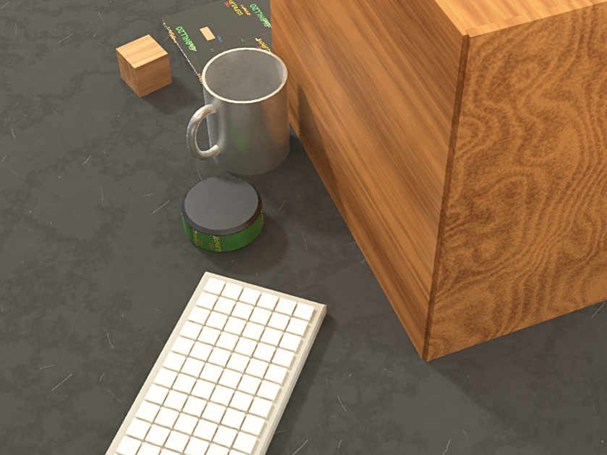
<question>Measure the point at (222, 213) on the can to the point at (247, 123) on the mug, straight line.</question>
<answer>103 mm</answer>
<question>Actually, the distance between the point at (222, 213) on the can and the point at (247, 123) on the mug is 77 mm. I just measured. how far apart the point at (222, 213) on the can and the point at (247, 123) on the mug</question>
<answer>77 mm</answer>
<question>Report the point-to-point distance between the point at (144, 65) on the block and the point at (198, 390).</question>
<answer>332 mm</answer>
